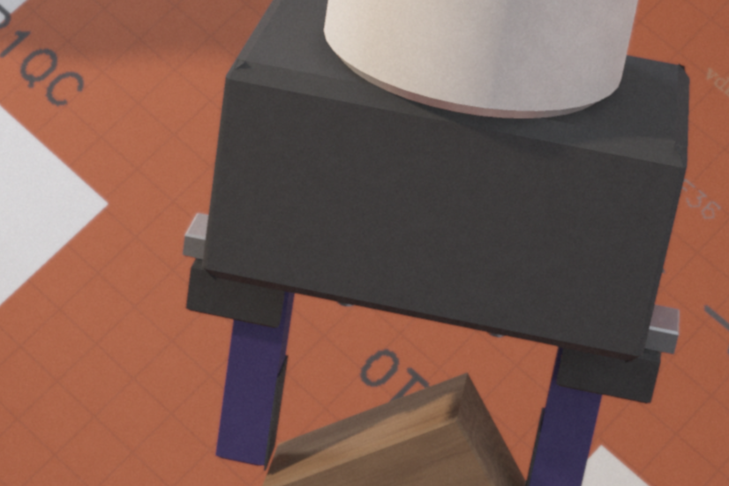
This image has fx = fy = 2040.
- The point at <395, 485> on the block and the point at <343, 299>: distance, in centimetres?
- 5.8 centimeters
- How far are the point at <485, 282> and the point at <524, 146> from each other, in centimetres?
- 3.3 centimeters
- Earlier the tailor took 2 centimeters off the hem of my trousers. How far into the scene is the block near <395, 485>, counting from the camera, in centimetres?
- 48.1 centimeters
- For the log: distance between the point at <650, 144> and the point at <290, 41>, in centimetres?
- 8.1 centimeters
